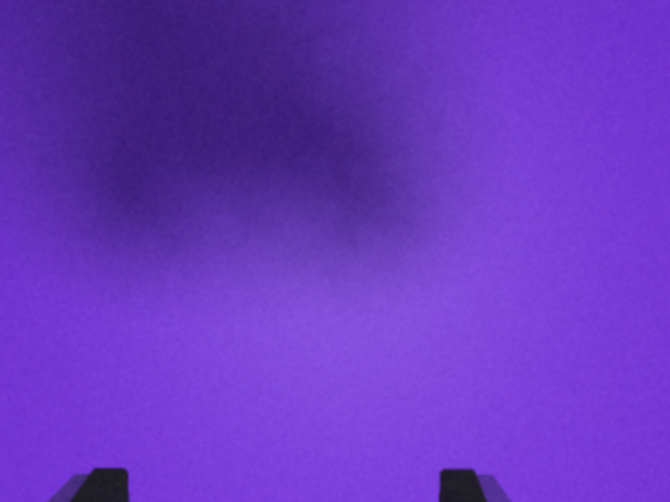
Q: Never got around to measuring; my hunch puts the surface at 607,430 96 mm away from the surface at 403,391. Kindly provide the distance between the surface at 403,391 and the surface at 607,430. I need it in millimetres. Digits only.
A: 85
